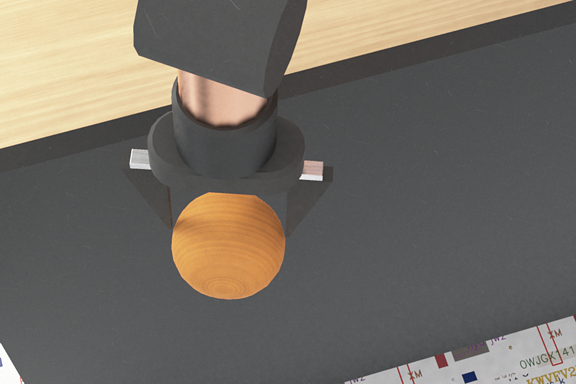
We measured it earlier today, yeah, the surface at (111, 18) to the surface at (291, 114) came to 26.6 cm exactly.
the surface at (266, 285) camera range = 95.7 cm
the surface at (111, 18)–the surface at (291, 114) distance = 26.6 cm
